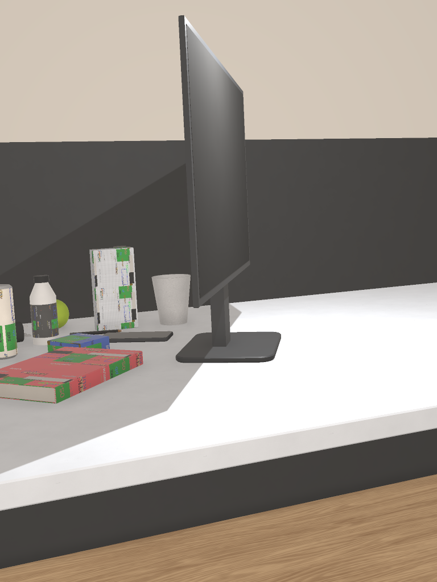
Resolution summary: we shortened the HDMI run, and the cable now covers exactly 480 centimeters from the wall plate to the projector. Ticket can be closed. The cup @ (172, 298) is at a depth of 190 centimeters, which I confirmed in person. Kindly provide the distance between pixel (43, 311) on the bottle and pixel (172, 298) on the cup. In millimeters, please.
370 millimetres

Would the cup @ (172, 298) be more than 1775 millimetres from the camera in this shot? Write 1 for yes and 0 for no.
1

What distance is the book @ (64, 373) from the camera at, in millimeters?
1286 millimetres

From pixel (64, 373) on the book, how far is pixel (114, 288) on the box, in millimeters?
607 millimetres

